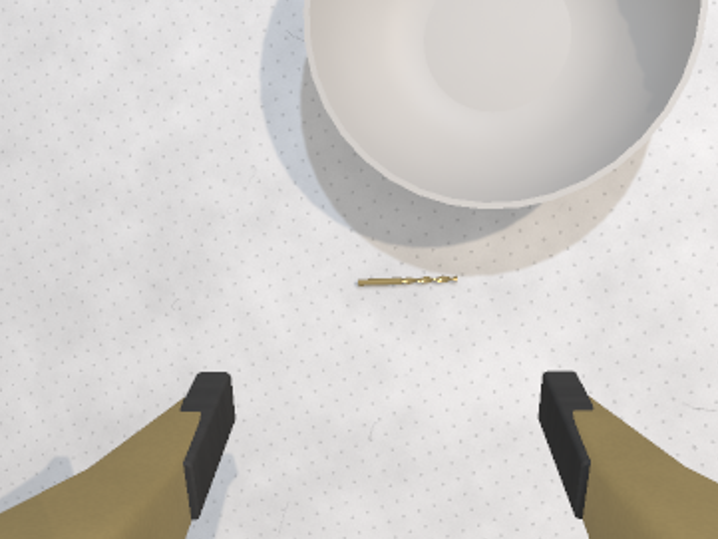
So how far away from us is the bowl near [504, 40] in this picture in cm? 34.1
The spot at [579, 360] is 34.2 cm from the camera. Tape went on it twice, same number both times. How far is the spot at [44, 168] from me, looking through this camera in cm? 40.2
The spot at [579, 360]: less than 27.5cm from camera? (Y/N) N.
